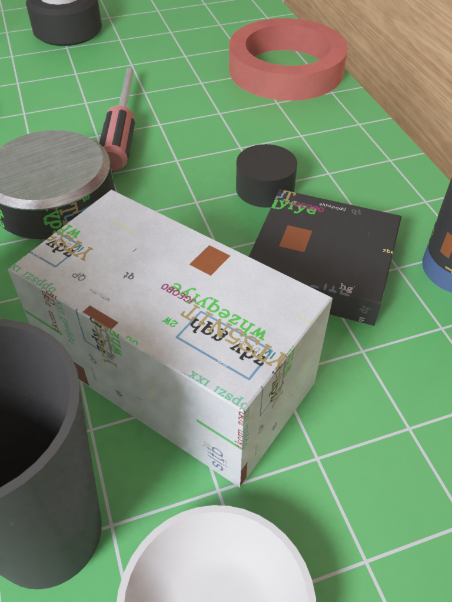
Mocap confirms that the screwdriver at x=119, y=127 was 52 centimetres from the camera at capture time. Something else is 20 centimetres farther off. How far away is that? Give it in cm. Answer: 72
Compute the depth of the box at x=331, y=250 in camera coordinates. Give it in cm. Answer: 42.4
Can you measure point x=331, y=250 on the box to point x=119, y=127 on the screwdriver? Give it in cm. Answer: 22.6
